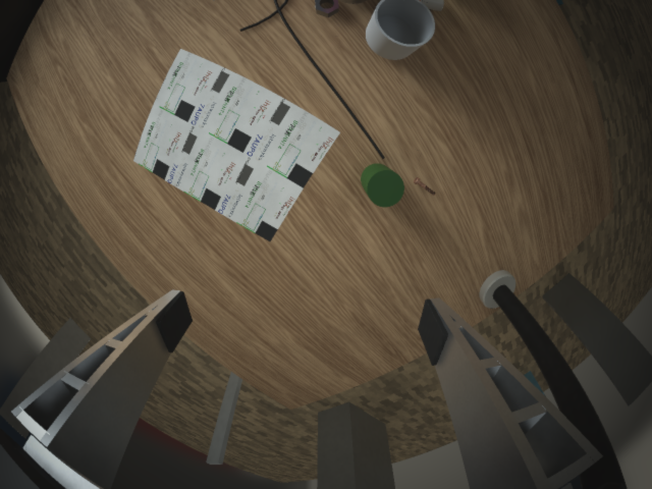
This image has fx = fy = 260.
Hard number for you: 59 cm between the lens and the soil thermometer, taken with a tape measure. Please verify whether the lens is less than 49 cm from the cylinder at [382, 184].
Yes.
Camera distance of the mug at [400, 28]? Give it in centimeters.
28
